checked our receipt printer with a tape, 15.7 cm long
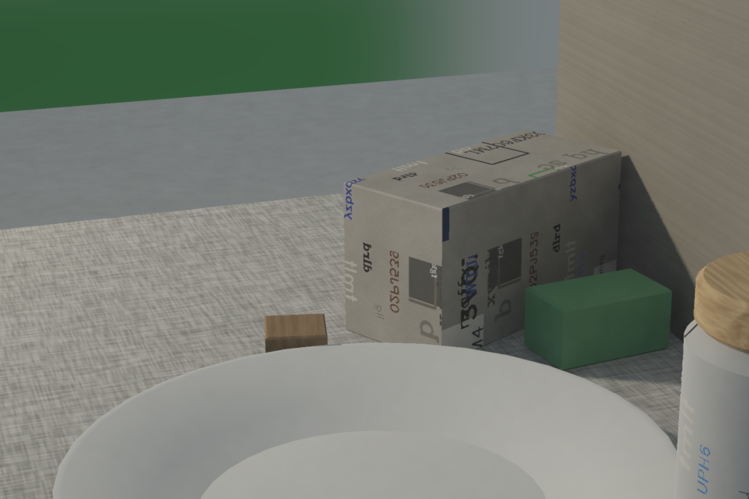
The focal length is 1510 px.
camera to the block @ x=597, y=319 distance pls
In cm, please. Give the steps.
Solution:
True size ≈ 6.9 cm
Edge pixels: (524, 332), (671, 306)
Apparent size = √((671 − 524)² + (332 − 306)²) = 149 px
Depth = focal length × true size / apparent size = 1510 × 6.9 / 149 = 69.9 cm
